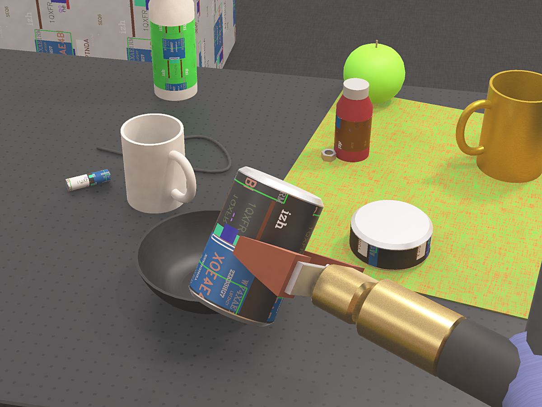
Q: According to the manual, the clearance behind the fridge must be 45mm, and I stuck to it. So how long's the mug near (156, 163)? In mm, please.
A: 111mm
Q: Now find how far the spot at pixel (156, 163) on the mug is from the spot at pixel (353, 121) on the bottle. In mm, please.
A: 244mm
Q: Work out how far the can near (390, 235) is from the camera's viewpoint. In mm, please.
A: 921mm
